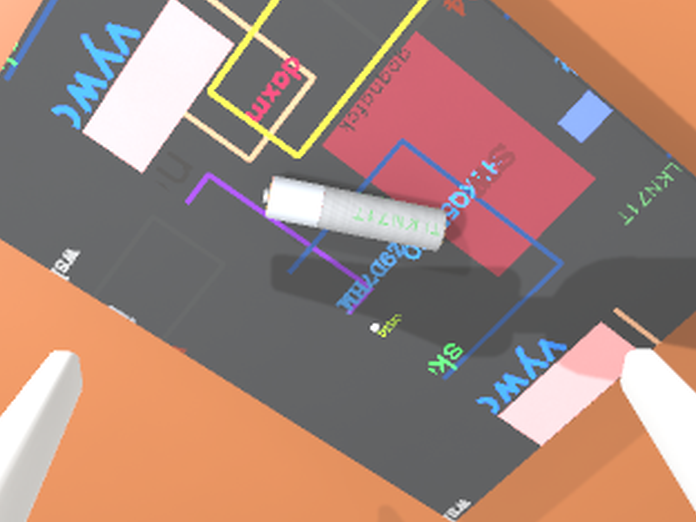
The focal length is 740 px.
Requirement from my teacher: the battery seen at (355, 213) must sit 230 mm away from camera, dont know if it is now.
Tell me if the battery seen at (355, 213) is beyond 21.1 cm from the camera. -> no
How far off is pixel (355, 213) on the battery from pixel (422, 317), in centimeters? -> 4.1
